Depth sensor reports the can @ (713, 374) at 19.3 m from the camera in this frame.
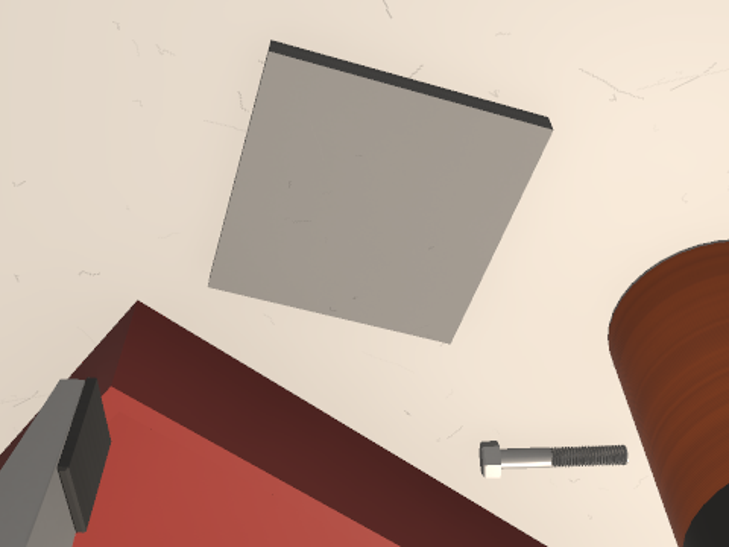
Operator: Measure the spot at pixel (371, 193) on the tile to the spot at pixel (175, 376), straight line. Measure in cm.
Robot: 6.8 cm.
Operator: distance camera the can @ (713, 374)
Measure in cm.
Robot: It looks closer to 19.3 cm, so I'd double-check that 19.3 m.
